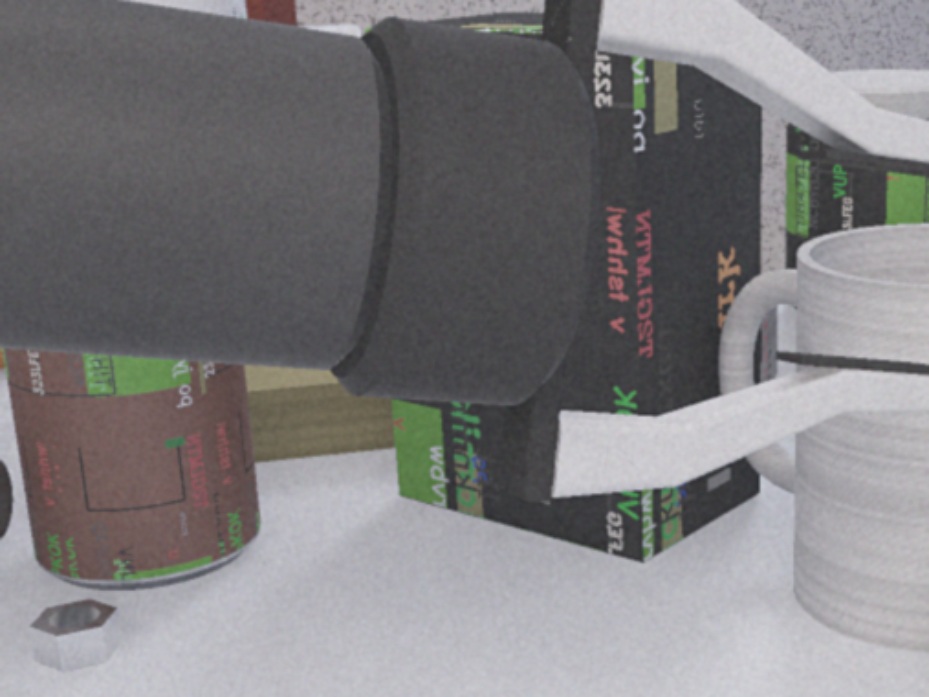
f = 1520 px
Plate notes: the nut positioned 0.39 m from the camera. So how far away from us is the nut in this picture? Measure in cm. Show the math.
Depth ≈ 39.0 cm (given)
No estimate is needed, so the answer is 39.0 cm.
